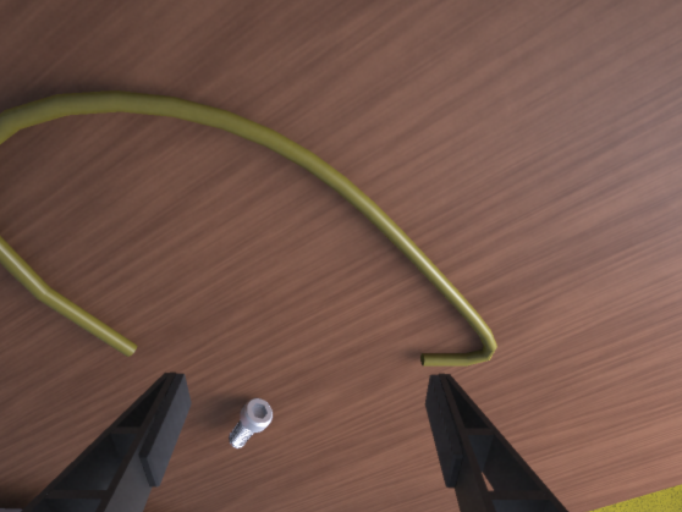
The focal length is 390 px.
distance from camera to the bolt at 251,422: 19.4 centimetres
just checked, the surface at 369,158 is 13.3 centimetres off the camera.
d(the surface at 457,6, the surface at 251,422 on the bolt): 19.1 centimetres
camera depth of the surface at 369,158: 13.3 centimetres
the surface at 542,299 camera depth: 18 centimetres
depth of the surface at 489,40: 11.4 centimetres
